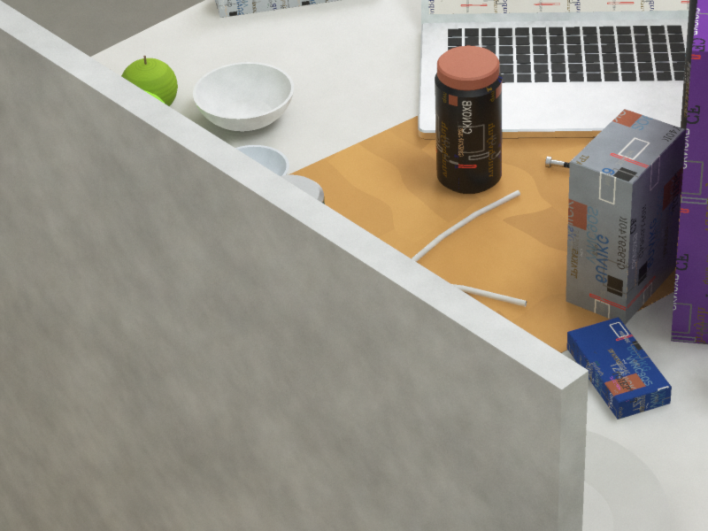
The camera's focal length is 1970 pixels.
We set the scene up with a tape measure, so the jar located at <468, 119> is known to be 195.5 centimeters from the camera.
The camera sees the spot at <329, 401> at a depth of 117.9 centimeters.
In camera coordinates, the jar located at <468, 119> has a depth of 195.5 centimeters.
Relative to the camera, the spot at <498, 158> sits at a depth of 200.6 centimeters.
